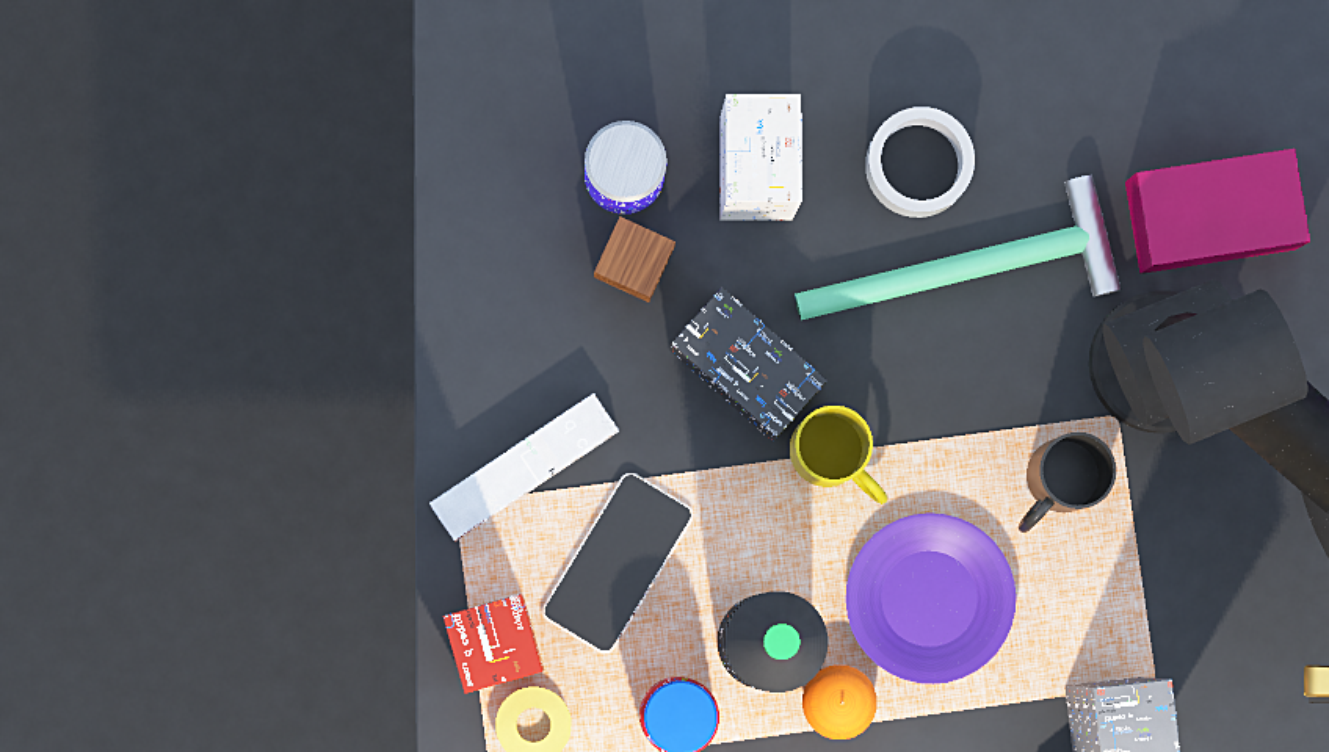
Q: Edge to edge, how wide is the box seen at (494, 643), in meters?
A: 0.07
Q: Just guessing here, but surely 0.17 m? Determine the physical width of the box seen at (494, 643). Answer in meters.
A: 0.07
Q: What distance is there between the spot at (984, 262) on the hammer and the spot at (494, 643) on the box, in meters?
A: 0.6
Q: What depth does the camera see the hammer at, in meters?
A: 3.67
